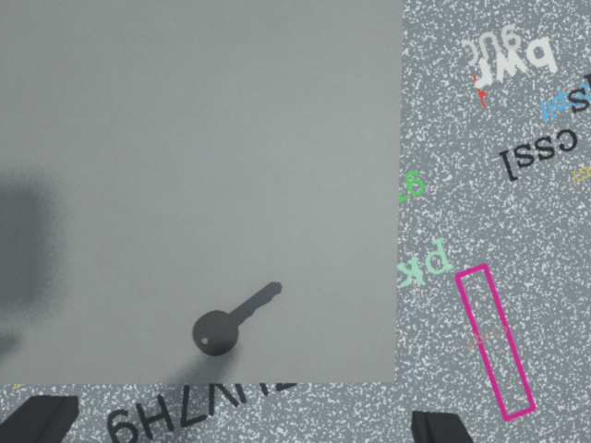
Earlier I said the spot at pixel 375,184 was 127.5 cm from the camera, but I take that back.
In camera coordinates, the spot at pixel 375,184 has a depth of 34.3 cm.
